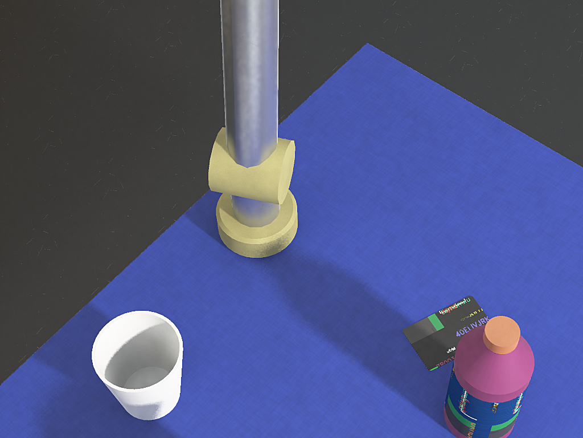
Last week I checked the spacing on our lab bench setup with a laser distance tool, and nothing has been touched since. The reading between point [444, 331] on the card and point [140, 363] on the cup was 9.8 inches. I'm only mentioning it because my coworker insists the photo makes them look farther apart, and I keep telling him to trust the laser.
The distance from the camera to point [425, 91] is 40.5 inches.
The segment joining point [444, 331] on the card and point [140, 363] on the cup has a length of 9.8 inches.
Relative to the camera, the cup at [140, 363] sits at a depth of 33.9 inches.
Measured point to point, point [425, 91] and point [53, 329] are 33.4 inches apart.
